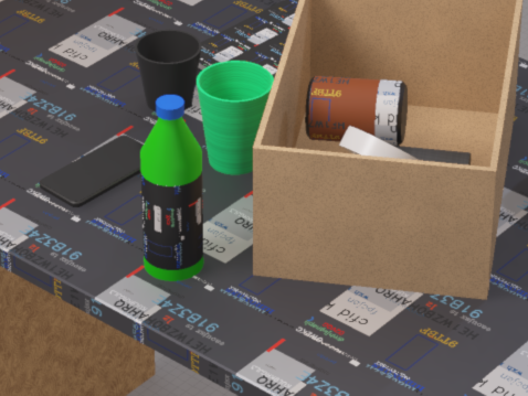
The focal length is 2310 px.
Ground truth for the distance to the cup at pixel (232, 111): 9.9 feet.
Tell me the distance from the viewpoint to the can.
9.7 feet
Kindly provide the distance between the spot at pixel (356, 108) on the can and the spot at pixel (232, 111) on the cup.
0.6 feet
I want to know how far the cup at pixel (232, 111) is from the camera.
9.9 feet
